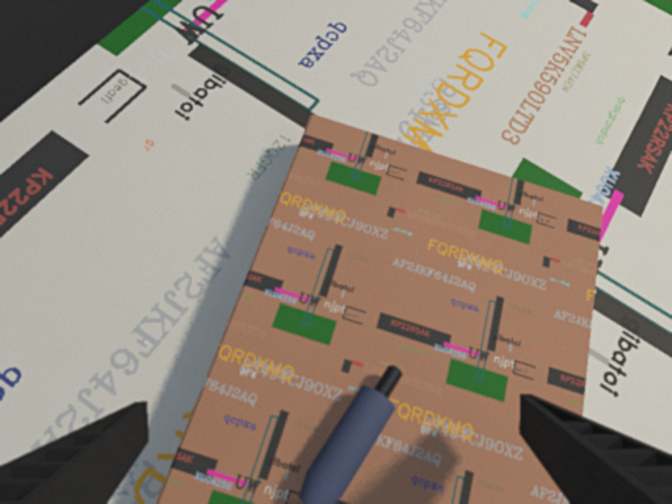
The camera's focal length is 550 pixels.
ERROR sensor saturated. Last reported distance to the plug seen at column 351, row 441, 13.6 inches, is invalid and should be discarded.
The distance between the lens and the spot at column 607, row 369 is 8.3 inches.
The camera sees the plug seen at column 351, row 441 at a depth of 6.3 inches.
